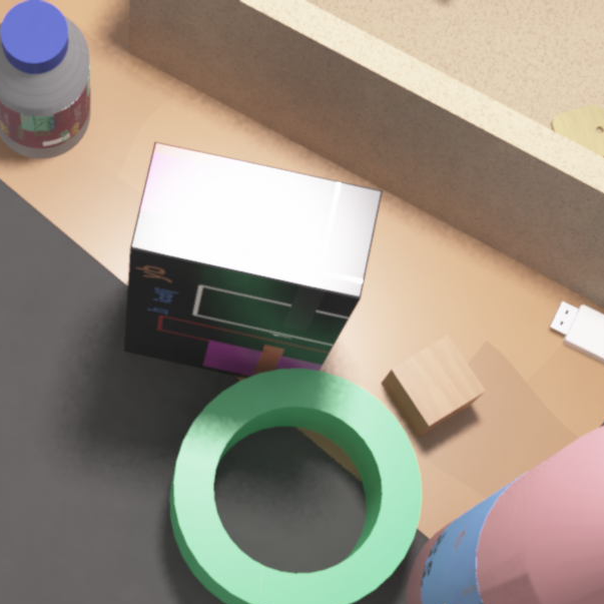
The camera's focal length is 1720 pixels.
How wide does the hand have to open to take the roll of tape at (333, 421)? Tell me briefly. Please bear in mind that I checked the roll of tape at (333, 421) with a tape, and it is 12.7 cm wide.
12.7 cm
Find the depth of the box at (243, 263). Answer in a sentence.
The camera is 73.3 cm from the box at (243, 263).
